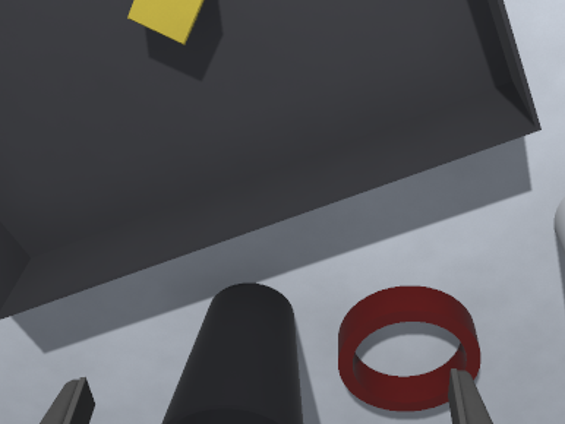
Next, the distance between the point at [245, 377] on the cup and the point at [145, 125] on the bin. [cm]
15
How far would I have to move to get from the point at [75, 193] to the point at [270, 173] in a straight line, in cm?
11.7
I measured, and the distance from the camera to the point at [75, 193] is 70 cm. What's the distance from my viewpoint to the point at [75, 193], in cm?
70
